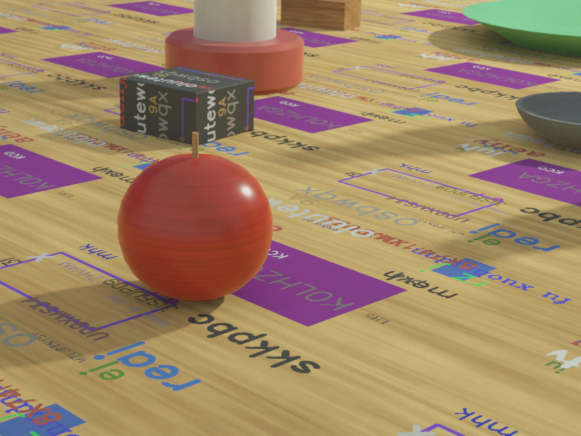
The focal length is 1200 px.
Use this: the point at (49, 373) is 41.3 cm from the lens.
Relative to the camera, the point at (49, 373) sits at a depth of 41.3 cm.
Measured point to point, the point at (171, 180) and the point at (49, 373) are 8.7 cm apart.
